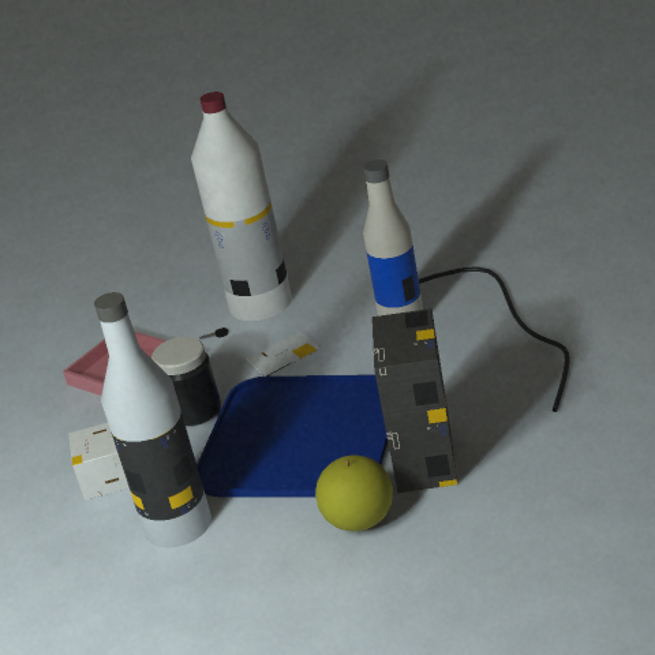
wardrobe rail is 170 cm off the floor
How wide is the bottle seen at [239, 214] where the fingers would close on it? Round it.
~9 cm
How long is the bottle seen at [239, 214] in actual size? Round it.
~32 cm
